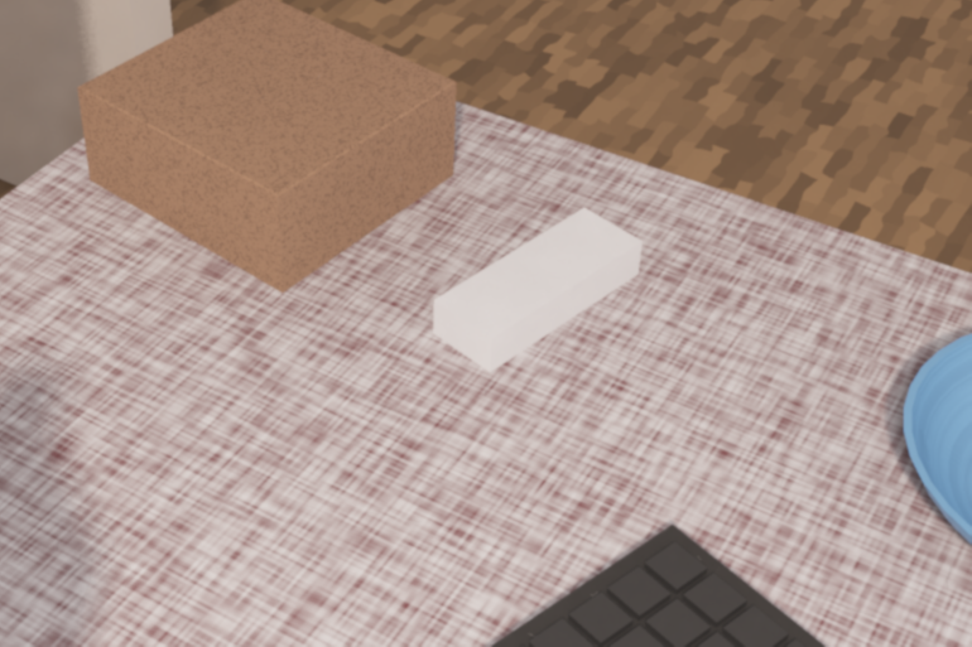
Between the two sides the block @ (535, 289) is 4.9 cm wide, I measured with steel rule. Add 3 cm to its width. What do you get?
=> 7.9 cm
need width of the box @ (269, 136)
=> 18.6 cm
